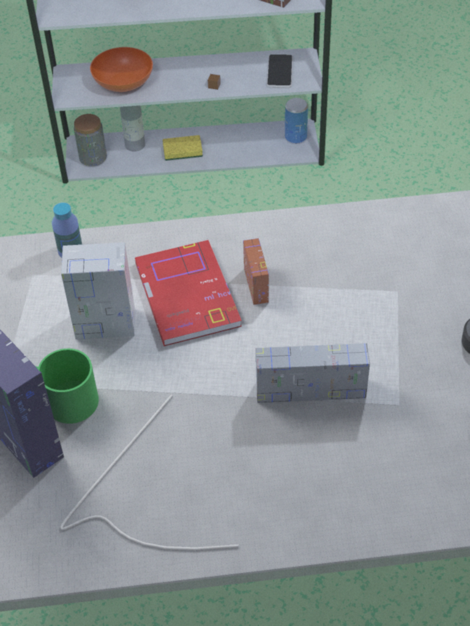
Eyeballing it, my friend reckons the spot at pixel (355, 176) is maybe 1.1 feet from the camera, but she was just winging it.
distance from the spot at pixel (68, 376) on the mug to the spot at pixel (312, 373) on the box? 1.3 feet
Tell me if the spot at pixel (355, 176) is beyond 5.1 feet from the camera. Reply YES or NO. YES
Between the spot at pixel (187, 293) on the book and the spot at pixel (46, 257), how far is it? 0.9 feet
